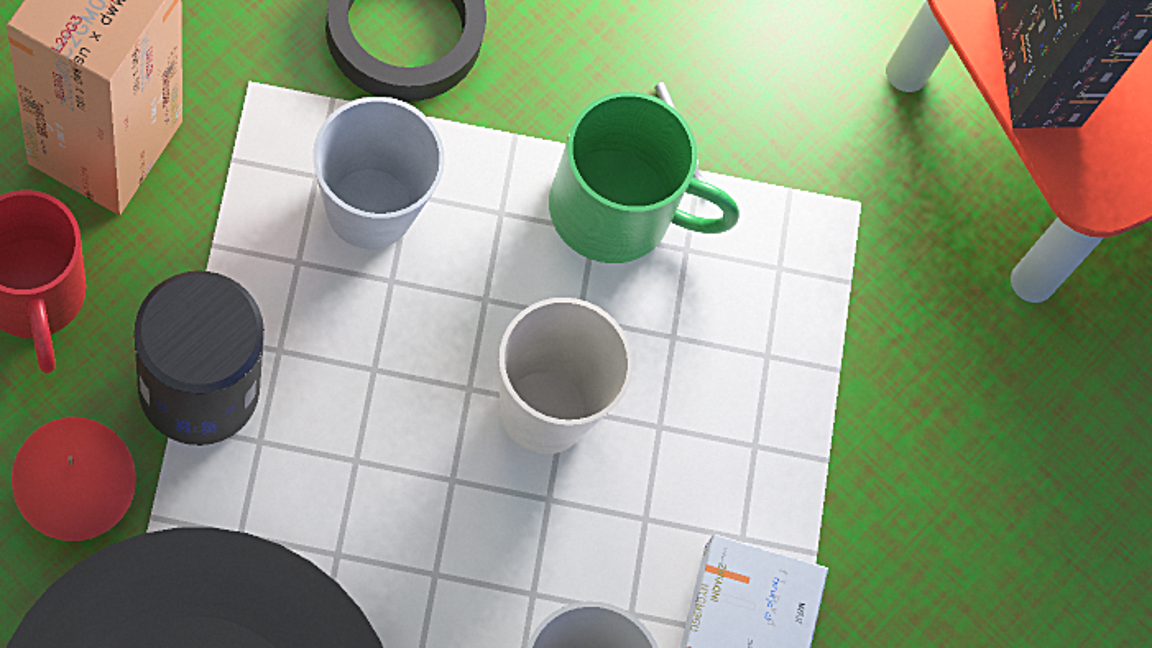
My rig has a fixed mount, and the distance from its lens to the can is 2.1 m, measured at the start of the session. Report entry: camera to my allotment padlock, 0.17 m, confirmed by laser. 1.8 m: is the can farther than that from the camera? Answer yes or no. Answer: Yes.
